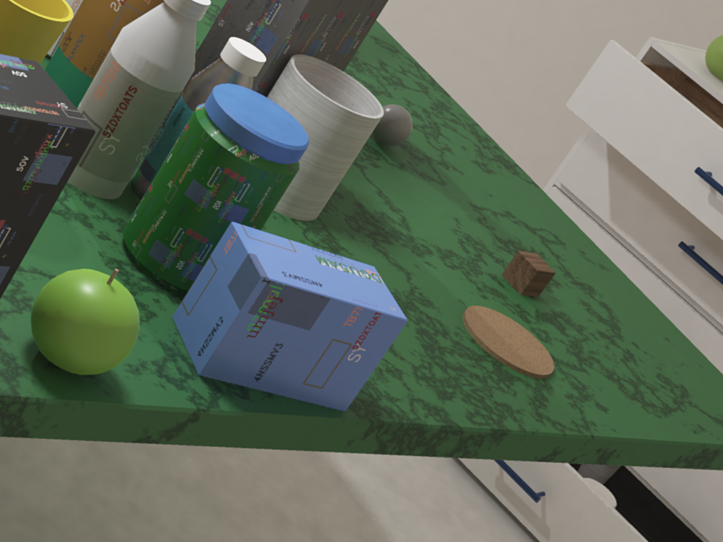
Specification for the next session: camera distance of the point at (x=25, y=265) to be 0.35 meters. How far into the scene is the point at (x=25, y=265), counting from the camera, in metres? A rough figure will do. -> About 1.06 meters
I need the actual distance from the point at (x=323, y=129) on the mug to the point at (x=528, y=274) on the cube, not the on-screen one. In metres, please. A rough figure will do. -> About 0.27 meters
